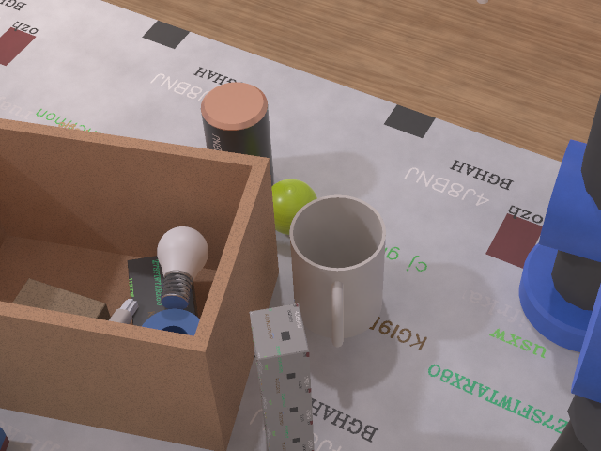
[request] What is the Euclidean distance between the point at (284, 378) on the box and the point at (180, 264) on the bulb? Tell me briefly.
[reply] About 184 millimeters, straight-line.
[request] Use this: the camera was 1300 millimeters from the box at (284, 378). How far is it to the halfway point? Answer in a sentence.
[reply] That comes to 650 millimeters.
